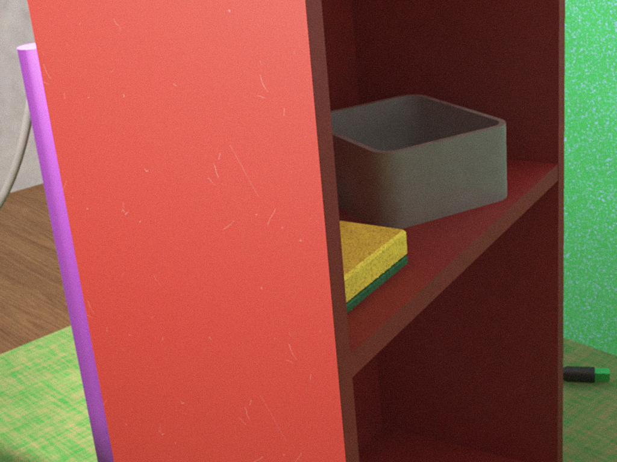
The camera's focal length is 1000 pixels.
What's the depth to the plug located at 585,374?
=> Approximately 42.9 inches.
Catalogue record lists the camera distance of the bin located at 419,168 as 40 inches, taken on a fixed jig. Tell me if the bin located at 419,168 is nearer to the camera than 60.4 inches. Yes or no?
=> Yes.
